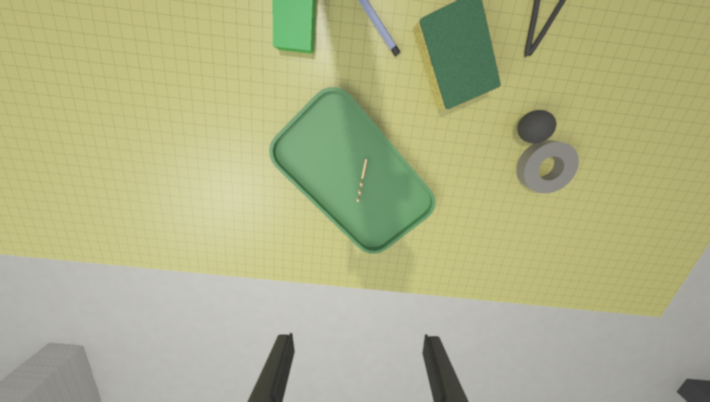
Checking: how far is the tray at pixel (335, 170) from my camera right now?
36.2 centimeters.
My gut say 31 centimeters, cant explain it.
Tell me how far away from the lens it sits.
36.2 centimeters.
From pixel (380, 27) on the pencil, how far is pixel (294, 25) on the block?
9.5 centimeters.
